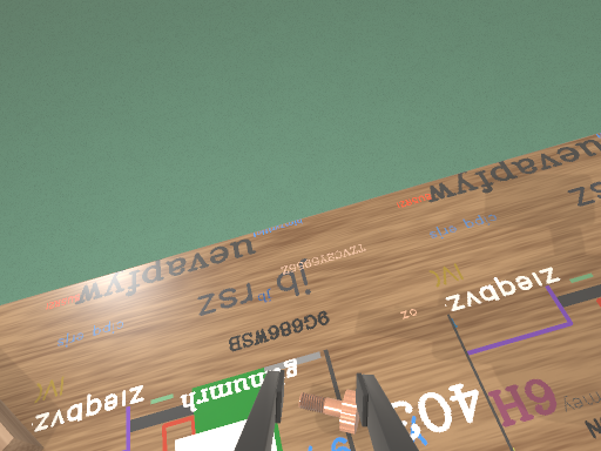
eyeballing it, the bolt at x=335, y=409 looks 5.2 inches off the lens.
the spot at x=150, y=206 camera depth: 55 inches
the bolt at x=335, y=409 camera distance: 8.7 inches
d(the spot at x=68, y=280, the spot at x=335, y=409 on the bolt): 49.3 inches
